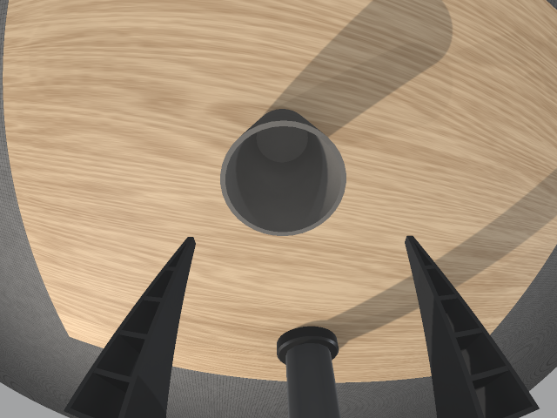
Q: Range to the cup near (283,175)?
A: 23.7 cm.
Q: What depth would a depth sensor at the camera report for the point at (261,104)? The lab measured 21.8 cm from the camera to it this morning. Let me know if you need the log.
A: 21.8 cm.
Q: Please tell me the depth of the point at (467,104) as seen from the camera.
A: 21 cm.
